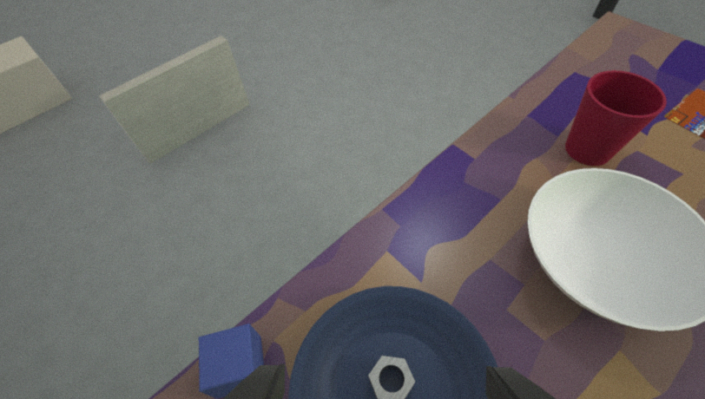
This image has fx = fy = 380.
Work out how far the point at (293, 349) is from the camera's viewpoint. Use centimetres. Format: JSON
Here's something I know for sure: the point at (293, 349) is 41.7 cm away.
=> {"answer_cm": 41.7}
